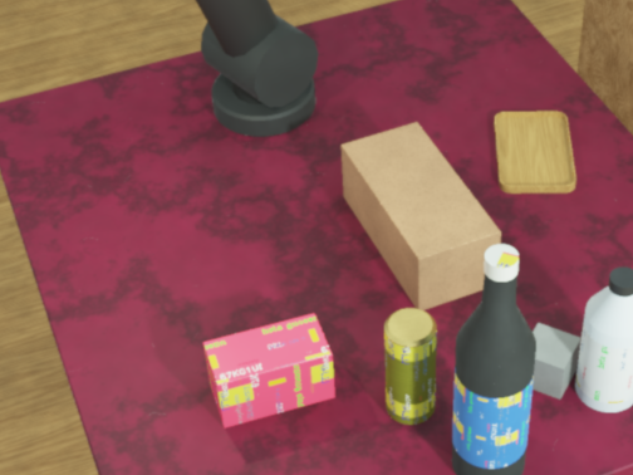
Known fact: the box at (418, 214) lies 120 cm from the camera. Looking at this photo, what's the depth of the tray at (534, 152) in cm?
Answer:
Roughly 136 cm.
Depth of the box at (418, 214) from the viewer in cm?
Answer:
120 cm.
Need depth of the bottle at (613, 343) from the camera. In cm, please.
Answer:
Roughly 105 cm.
